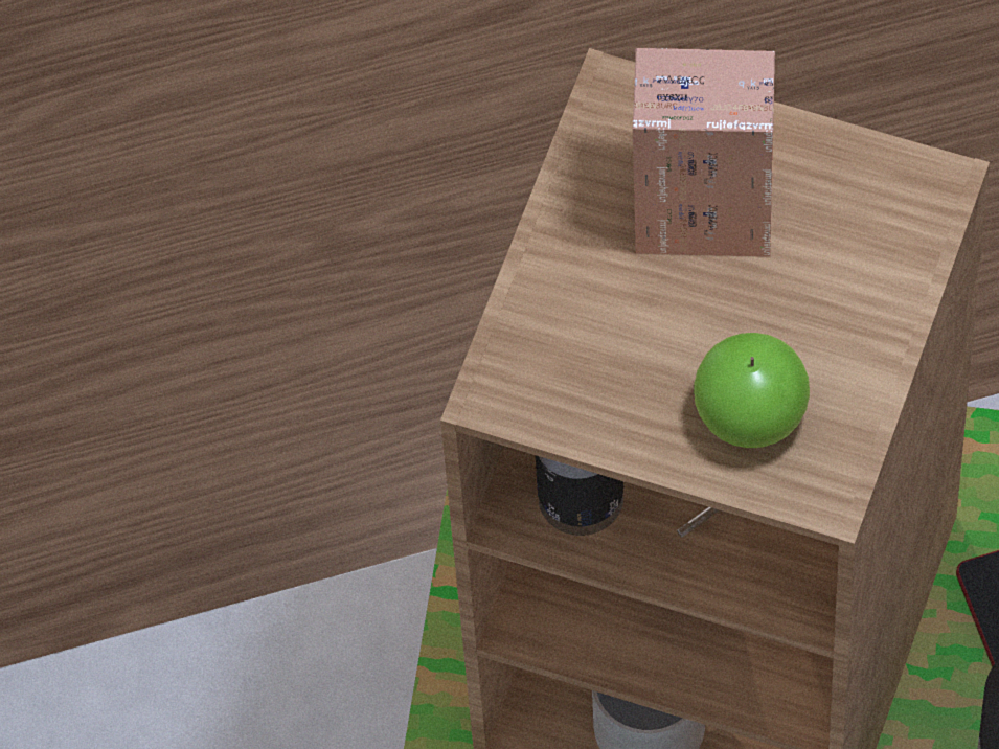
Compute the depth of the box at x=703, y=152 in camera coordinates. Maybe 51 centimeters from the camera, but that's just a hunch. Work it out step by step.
Physical size ≈ 9.4 cm
Endpoints: (633, 150), (772, 154)
Size in the image = √((772 - 633)² + (154 - 150)²) = 139 px
Focal length ≈ 5270 px
Depth = focal length × physical size / size in the image = 5270 × 9.4 / 139 = 356.4 cm
